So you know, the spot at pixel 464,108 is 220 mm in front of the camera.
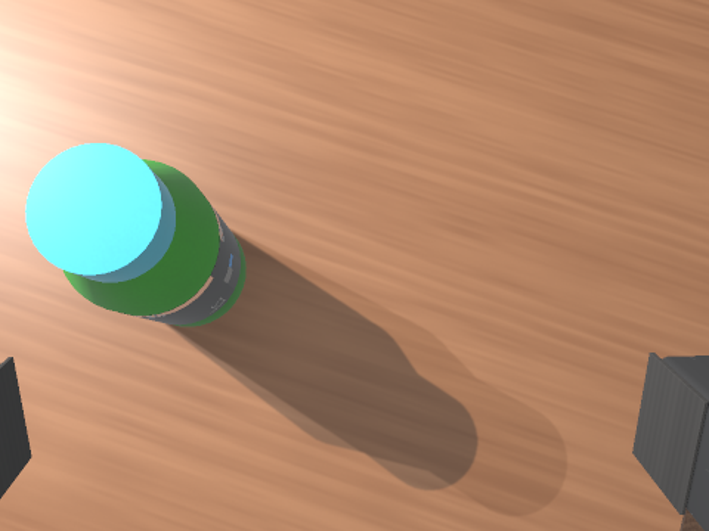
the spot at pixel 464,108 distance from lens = 220 mm
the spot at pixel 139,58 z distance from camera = 218 mm
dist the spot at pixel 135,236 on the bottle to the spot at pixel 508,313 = 131 mm
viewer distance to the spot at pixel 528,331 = 209 mm
